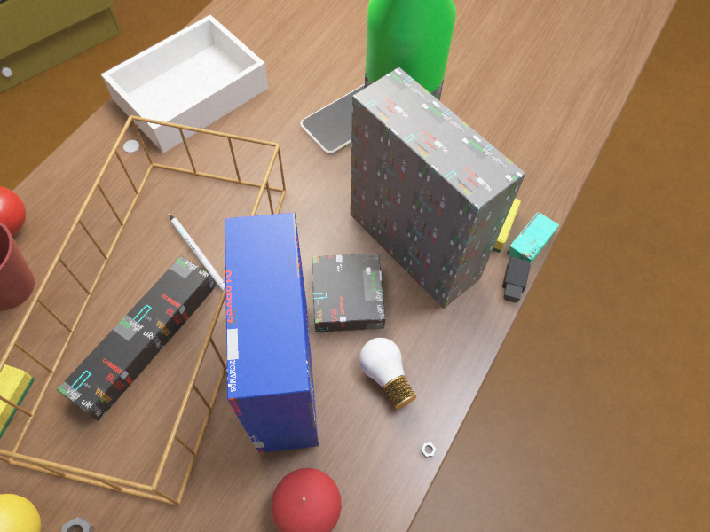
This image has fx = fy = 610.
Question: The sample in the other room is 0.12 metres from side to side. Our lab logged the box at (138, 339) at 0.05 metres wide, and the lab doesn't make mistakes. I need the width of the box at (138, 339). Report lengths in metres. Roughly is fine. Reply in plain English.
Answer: In reality, the box at (138, 339) is 0.05 metres wide.

